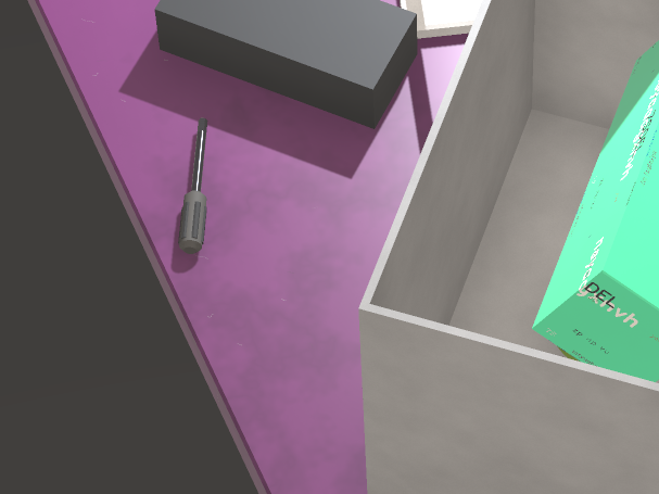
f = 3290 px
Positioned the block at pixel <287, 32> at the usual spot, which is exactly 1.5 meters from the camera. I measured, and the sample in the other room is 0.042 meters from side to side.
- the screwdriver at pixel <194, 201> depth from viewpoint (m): 1.48
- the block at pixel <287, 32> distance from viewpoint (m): 1.5
